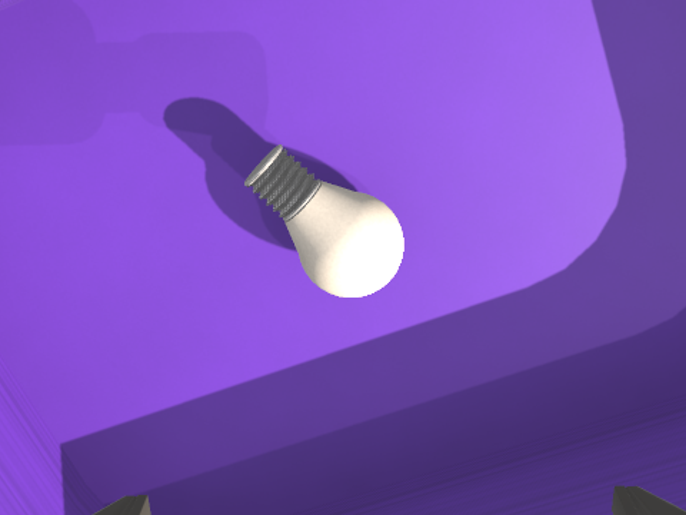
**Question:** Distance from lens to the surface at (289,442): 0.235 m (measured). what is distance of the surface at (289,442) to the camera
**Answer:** 0.235 m

